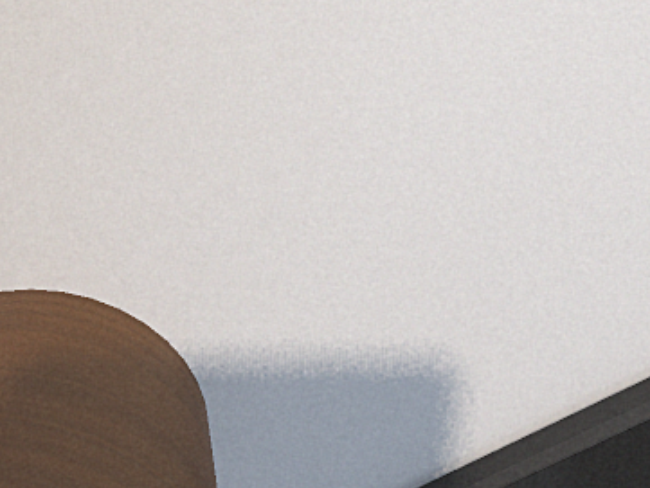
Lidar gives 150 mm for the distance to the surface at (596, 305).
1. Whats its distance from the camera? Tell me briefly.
It's 150 mm.
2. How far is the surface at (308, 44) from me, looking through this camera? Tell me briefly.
130 mm from the camera.
